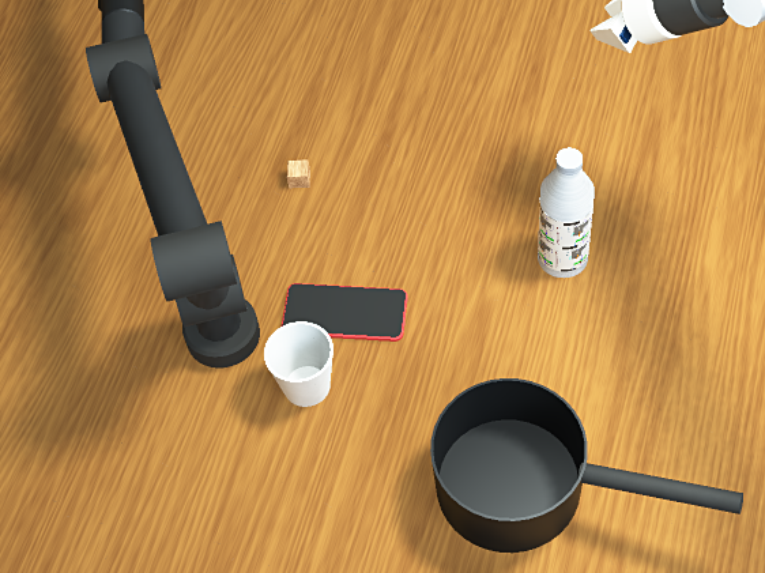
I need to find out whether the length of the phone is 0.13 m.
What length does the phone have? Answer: 0.15 m
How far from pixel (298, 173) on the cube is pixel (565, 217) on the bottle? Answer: 0.38 m
